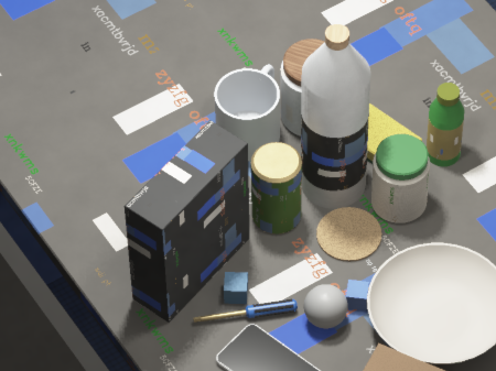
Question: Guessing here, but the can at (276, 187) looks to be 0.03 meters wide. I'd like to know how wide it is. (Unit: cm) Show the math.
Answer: Depth ~ 318.1 cm
Opposite edges: (251, 188), (301, 188)
Size in the image = 301 - 251 = 50 px
Focal length ~ 2450 px
Actual size = depth * size in the image / focal length = 318.1 * 50 / 2450 = 6.5 cm
